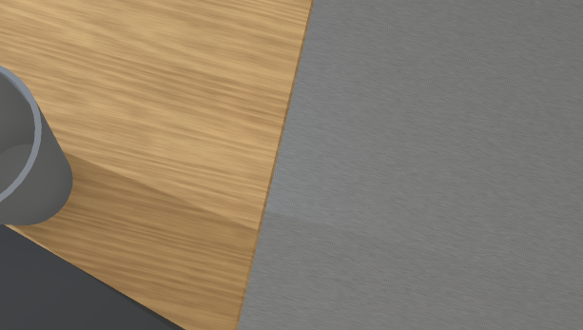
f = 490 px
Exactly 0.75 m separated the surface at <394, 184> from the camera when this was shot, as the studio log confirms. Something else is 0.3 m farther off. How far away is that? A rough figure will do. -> 1.05 m
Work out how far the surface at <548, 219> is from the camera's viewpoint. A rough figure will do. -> 0.77 m
